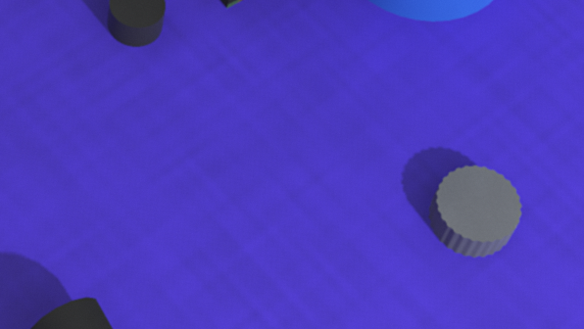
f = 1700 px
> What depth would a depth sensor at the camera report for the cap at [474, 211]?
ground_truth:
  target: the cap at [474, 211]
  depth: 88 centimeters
88 centimeters
